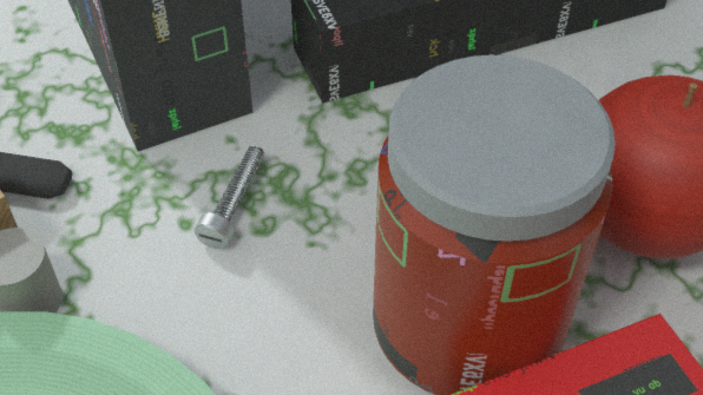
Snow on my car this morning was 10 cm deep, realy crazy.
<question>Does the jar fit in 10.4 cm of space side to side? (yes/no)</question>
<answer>Yes.</answer>
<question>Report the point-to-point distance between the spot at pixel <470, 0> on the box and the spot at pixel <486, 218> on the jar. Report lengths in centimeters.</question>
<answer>~19.2 cm</answer>
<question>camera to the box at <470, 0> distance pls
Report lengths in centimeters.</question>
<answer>Estimated at 44.2 cm.</answer>
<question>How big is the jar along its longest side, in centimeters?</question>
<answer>Maybe 11 cm.</answer>
